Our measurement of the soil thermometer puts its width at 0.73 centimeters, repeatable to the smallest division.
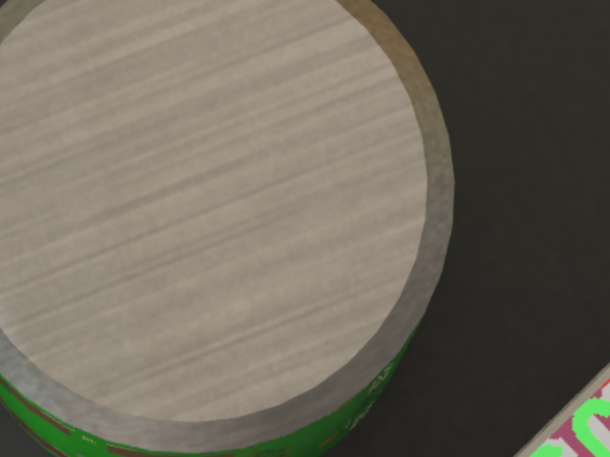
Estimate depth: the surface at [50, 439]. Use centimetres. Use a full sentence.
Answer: Seen from the camera, the surface at [50, 439] lies at a depth of 70 centimeters.
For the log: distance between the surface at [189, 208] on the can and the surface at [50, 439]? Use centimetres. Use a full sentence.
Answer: Taking depth into account, the surface at [189, 208] on the can and the surface at [50, 439] are 7.5 centimeters apart.
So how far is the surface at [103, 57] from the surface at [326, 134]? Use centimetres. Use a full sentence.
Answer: In the real scene, the surface at [103, 57] and the surface at [326, 134] are separated by 3.3 centimeters, point to point.
